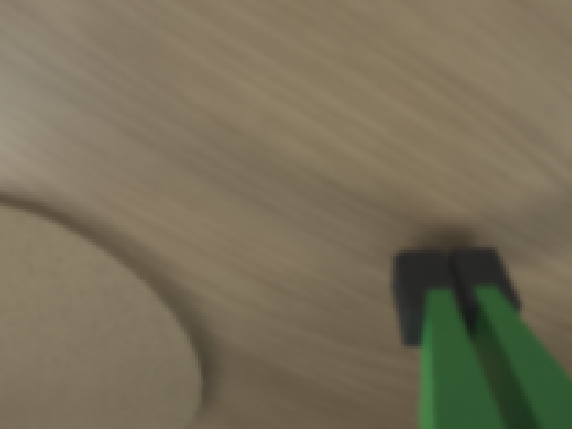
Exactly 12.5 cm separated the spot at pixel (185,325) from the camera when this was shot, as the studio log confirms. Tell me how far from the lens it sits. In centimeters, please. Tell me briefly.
Based on your figure, 12.5 cm.
